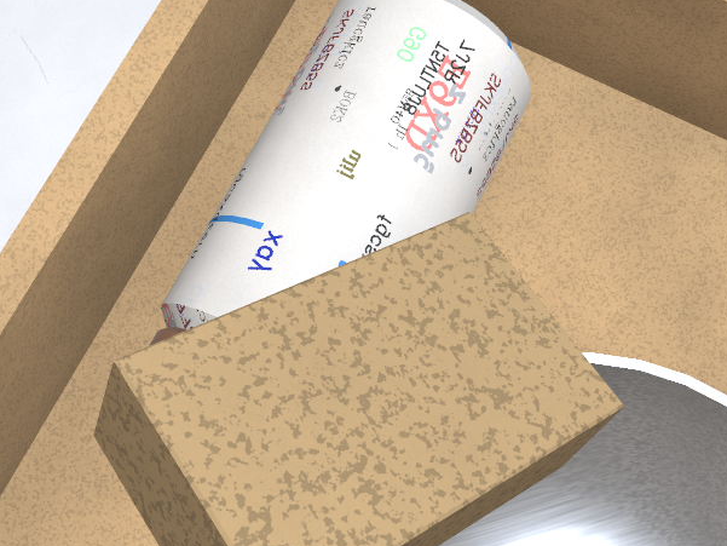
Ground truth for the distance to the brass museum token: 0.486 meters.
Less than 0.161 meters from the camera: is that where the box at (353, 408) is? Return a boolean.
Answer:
False
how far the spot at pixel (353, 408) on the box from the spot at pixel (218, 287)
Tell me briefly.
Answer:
About 0.071 meters, straight-line.
